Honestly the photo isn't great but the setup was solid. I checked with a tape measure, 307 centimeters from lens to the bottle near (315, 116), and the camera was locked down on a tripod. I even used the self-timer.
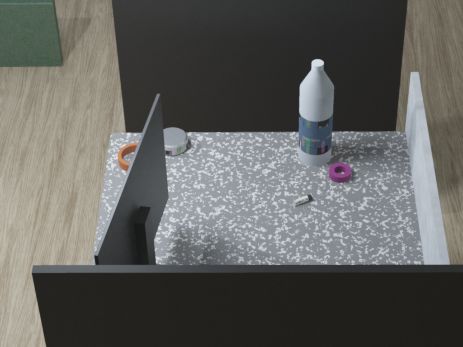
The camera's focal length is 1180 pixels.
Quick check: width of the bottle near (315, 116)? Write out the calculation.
Distance from the camera ≈ 307.0 cm, as given
Opposite edges: (299, 112), (332, 113)
Span in pixels = sqrt((332 - 299)^2 + (113 - 112)^2) = 33 px
True span = distance from the camera * span in pixels / focal length = 307.0 * 33 / 1180 = 8.6 cm
